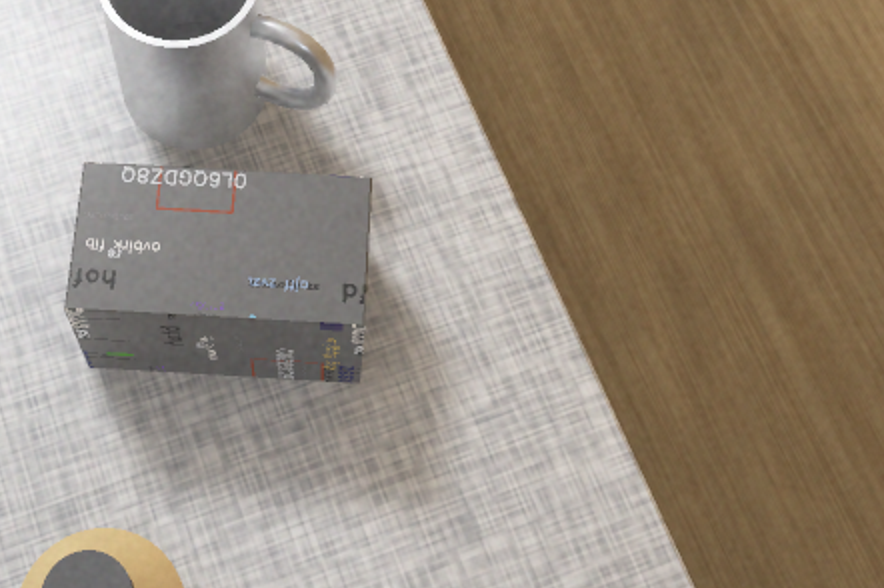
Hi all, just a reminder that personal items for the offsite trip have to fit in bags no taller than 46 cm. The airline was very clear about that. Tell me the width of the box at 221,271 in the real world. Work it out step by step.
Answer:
Depth ≈ 61.5 cm
Edge pixels: (71, 263), (366, 280)
Span in the image = √((366 - 71)² + (280 - 263)²) = 295 px
Focal length ≈ 1590 px
Actual span = depth · span in the image / focal length = 61.5 · 295 / 1590 = 11.4 cm
